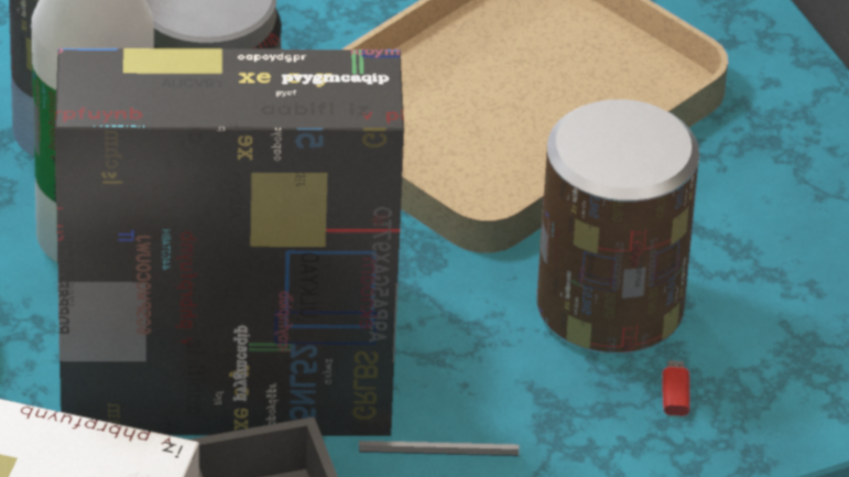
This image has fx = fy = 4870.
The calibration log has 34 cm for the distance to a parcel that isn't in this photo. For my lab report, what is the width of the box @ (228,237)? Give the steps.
Depth ≈ 228.7 cm
Opposite edges: (58, 241), (399, 243)
Size in pixels = sqrt((399 - 58)^2 + (243 - 241)^2) = 341 px
Physical size = depth * size in pixels / focal length = 228.7 * 341 / 4870 = 16.0 cm
